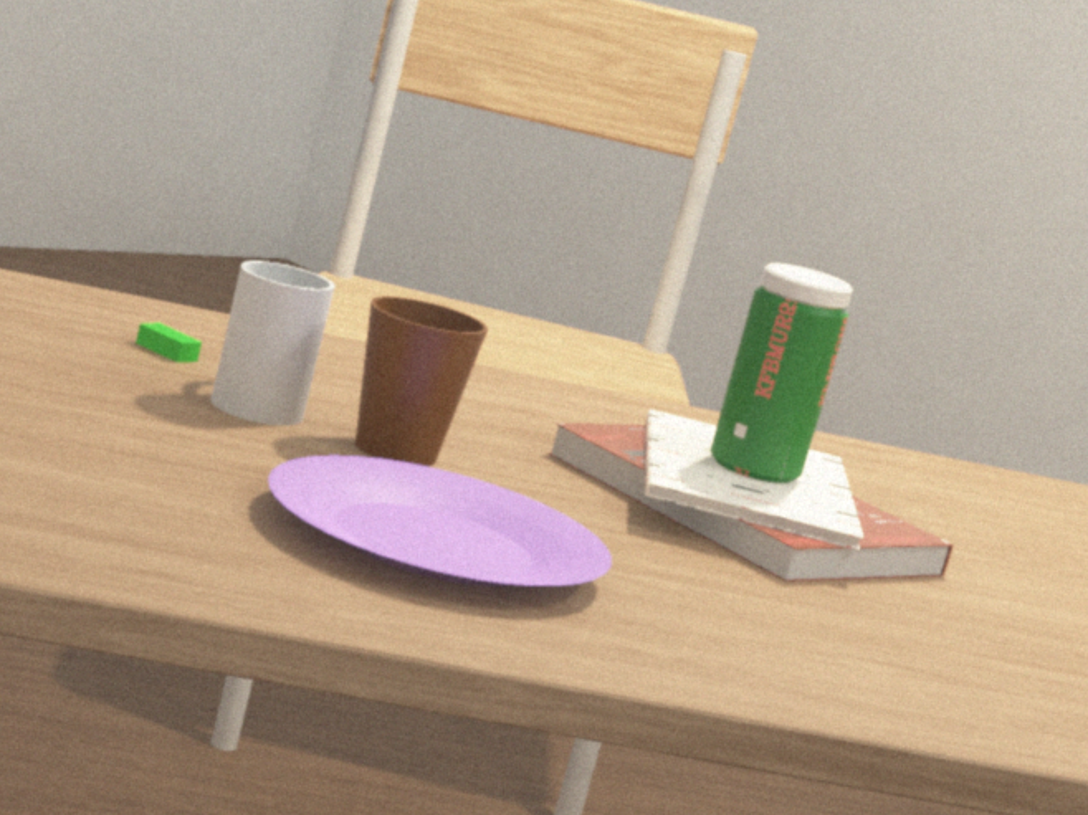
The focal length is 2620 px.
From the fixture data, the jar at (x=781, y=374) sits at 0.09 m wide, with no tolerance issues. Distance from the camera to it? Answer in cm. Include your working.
Physical size = 9.0 cm (given)
Edges: (734, 360), (828, 387)
Size in pixels = sqrt((828 - 734)^2 + (387 - 360)^2) = 98 px
Distance = focal length * physical size / size in pixels = 2620 * 9.0 / 98 = 240.6 cm
